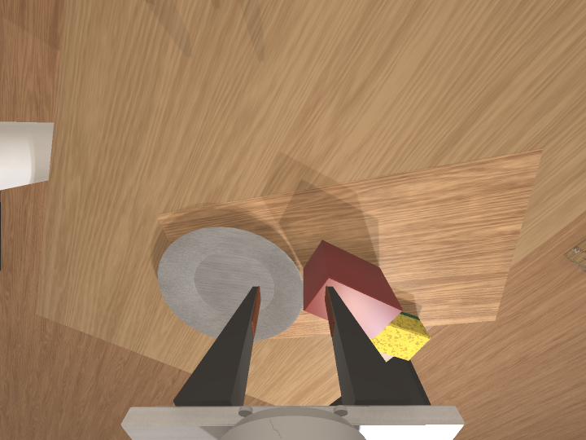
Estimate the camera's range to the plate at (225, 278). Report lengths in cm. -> 31.5 cm
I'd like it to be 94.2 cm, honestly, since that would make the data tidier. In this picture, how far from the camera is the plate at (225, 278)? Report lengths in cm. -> 31.5 cm
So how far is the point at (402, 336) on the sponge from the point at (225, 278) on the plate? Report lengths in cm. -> 27.6 cm
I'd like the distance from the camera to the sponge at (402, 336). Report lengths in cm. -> 30.2 cm
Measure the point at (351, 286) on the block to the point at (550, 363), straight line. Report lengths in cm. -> 212.8 cm
